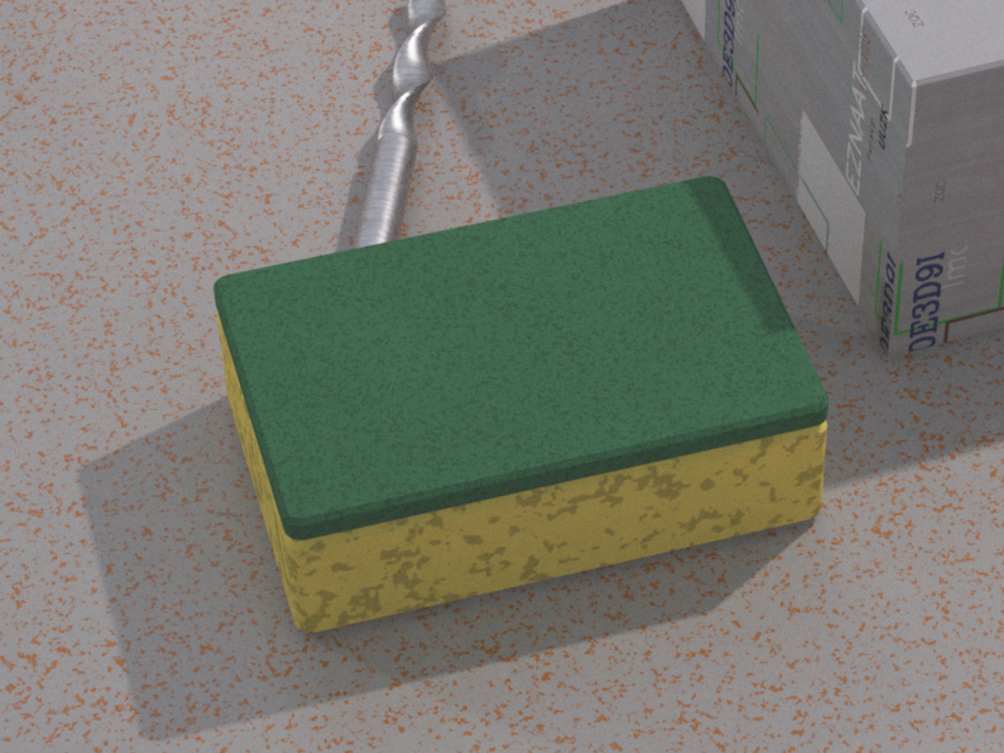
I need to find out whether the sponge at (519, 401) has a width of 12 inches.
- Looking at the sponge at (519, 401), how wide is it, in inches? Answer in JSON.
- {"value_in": 2.9}
